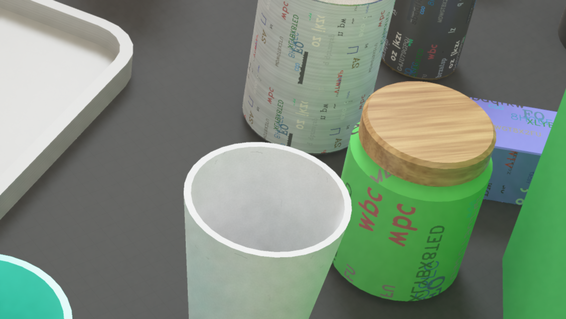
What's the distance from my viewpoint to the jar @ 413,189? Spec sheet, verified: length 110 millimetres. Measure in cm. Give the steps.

Physical span ~ 11.0 cm (from the question)
Opposite edges: (374, 295), (443, 86)
Span in pixels = sqrt((443 - 374)**2 + (295 - 86)**2) = 220 px
Focal length ~ 1190 px
Distance from the camera = focal length * physical span / span in pixels = 1190 * 11.0 / 220 = 59.5 cm
